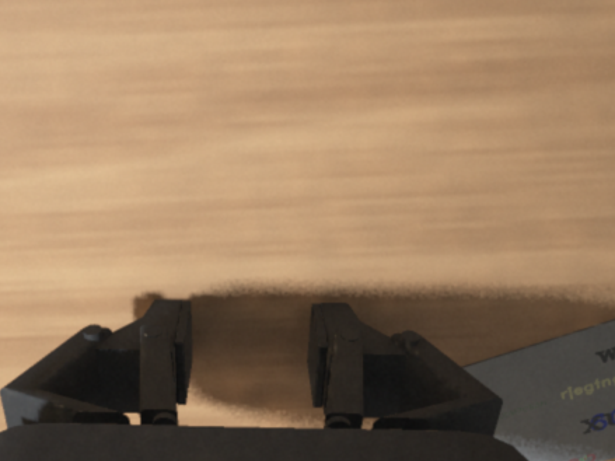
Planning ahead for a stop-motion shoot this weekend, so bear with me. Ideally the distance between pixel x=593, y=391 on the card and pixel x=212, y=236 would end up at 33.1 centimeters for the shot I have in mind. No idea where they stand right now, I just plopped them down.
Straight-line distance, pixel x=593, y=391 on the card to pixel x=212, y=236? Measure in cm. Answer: 12.5 centimeters
